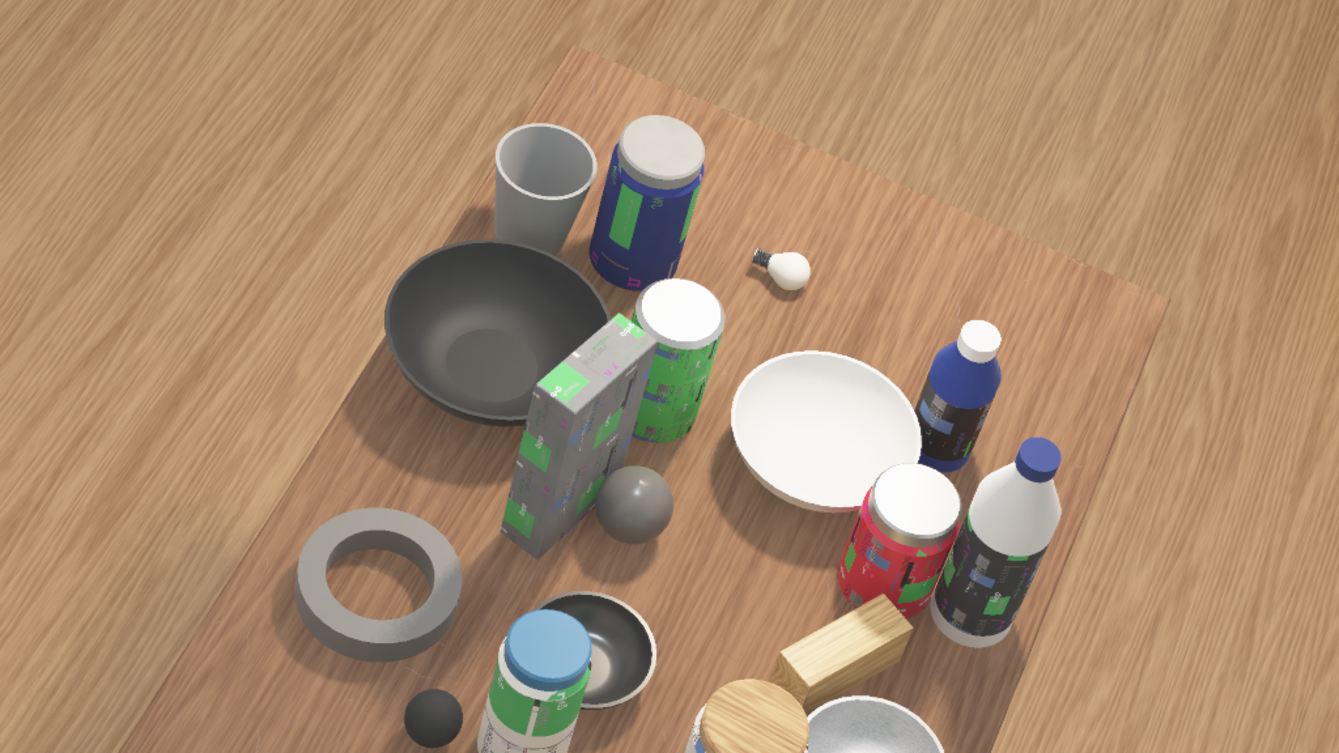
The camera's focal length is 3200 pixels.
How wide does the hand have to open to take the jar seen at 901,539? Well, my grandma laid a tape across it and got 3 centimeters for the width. 3 centimeters
